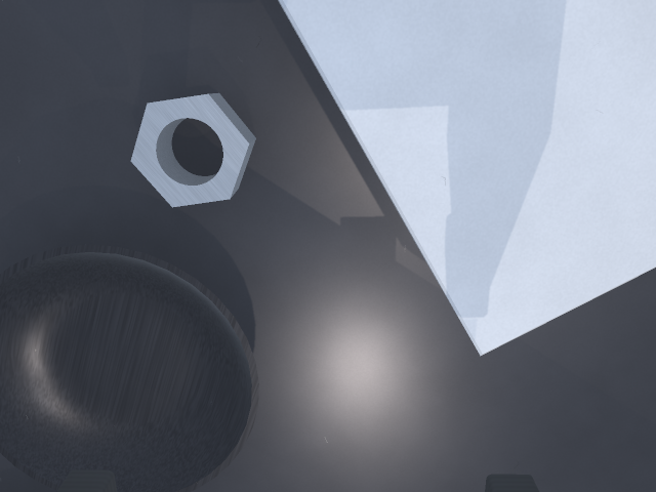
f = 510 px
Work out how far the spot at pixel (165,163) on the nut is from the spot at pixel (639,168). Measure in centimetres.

15.6

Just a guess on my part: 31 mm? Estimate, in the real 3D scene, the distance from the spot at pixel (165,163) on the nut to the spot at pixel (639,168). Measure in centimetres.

15.6

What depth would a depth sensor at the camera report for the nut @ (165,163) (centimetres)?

19.5

